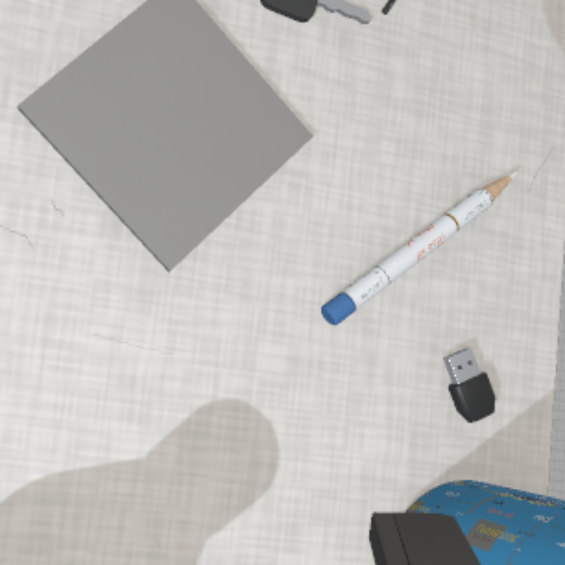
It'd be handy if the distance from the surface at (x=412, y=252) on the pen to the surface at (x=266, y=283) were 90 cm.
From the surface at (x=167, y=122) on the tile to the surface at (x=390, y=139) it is 10 cm.
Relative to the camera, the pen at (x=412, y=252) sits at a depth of 31 cm.
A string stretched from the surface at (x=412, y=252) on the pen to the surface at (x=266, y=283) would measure 6 cm.
